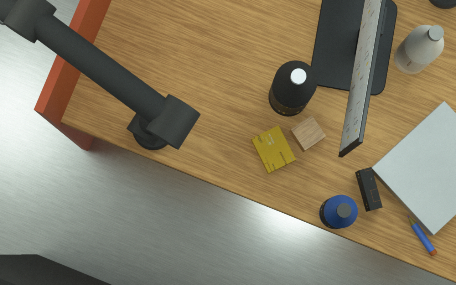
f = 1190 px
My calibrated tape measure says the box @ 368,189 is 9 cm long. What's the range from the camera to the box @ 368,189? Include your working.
Actual span = 9.0 cm (as stated)
Endpoints: (363, 169), (374, 209)
Span in the image = sqrt((374 - 363)^2 + (209 - 169)^2) = 41 px
Distance from the camera = focal length * actual span / span in the image = 1190 * 9.0 / 41 = 261.2 cm
